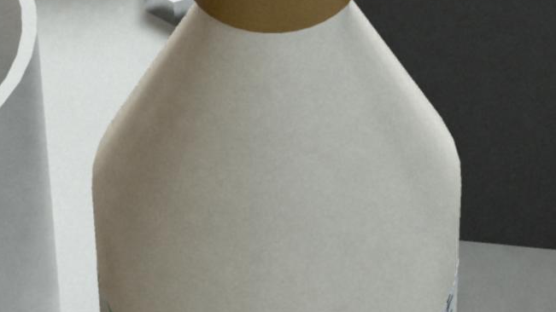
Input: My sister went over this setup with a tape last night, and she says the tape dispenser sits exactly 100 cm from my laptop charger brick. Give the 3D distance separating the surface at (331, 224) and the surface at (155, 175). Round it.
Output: Approximately 3 cm
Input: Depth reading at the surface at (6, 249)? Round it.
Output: Approximately 75 cm
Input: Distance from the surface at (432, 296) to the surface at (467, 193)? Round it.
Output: Approximately 18 cm
